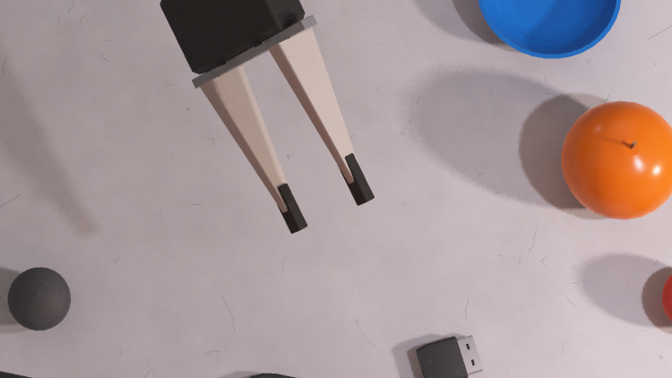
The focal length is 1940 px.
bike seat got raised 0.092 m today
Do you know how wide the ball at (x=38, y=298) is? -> About 0.04 m.
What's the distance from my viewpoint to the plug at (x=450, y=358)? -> About 1.22 m.
